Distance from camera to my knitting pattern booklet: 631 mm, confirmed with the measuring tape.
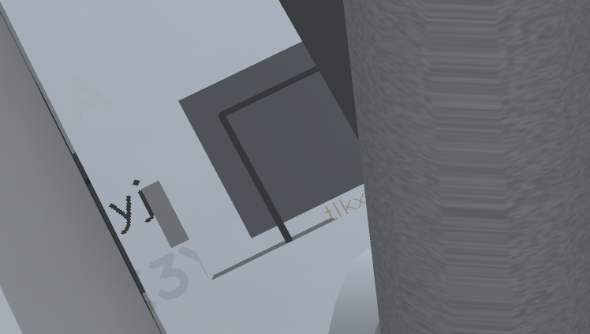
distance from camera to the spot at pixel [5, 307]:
738 mm
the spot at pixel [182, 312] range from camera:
710 mm
